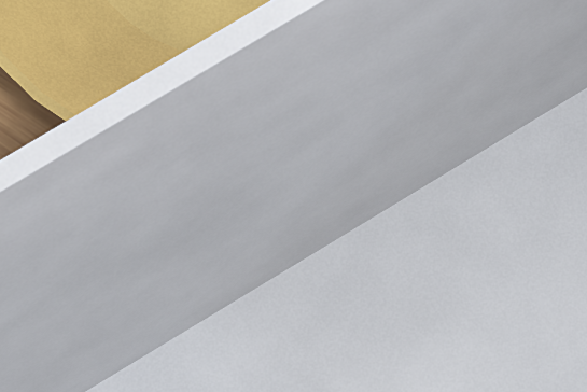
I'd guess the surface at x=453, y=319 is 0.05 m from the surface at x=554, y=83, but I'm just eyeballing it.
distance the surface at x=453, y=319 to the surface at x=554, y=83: 0.07 m
